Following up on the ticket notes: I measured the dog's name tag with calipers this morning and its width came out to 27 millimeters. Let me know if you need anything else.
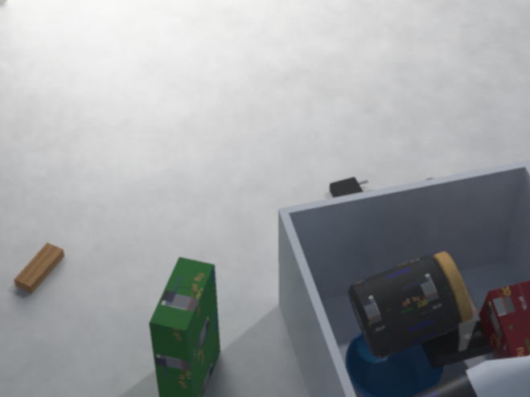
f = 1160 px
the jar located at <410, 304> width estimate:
119 millimeters
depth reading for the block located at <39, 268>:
1419 millimeters
